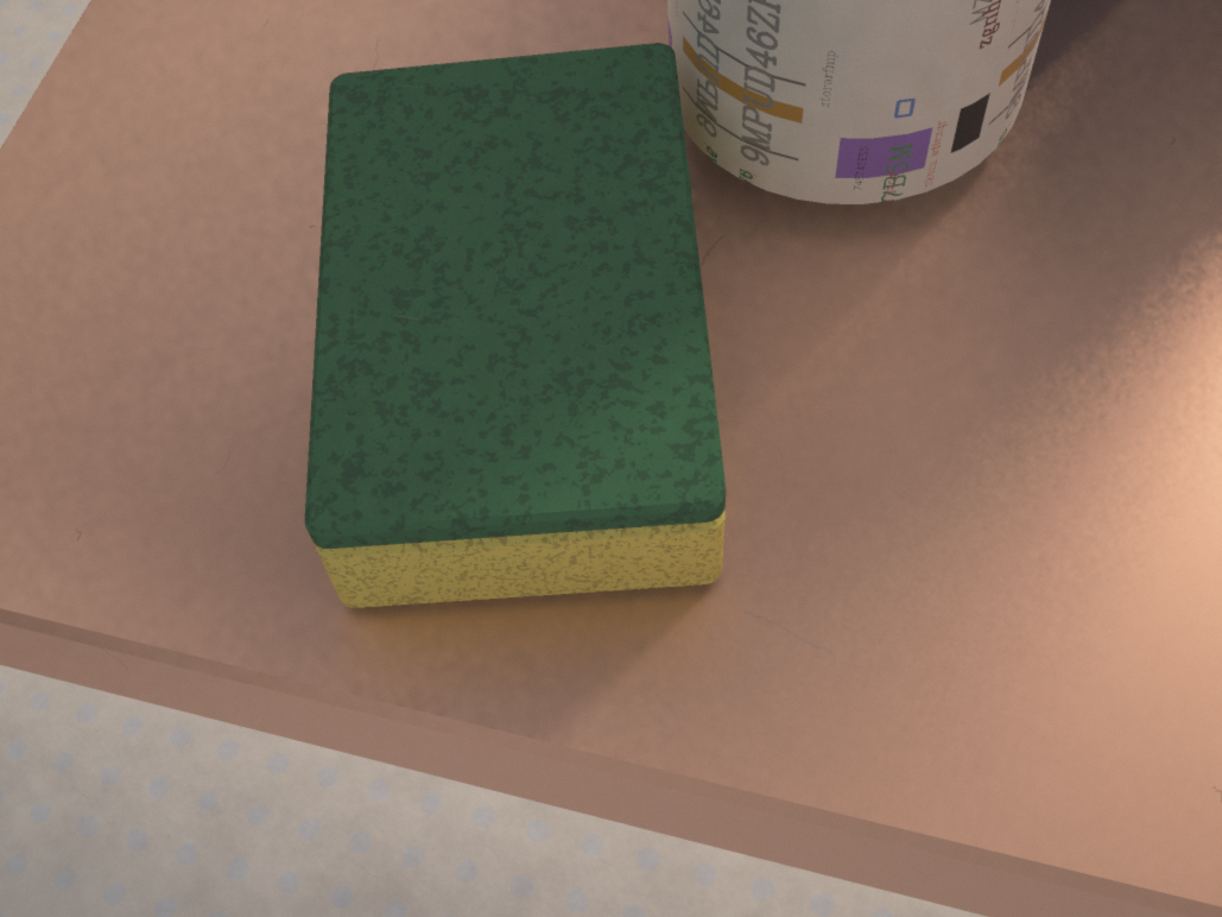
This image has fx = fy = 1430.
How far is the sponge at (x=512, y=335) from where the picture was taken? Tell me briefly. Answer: 240 mm, roughly.
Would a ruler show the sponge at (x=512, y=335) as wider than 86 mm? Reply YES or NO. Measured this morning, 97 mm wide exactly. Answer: YES
